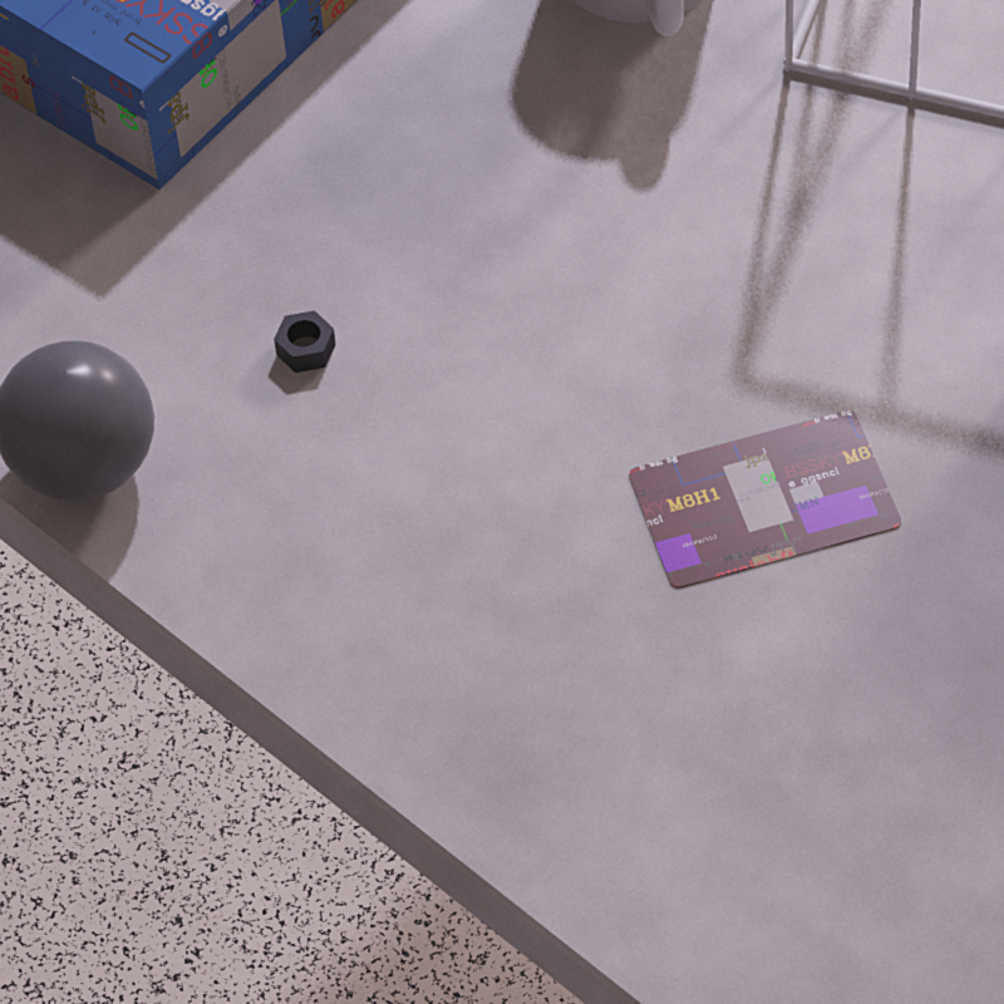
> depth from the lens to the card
4.8 feet.
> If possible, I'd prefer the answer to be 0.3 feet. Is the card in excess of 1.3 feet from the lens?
Yes.
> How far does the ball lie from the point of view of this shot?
4.7 feet.
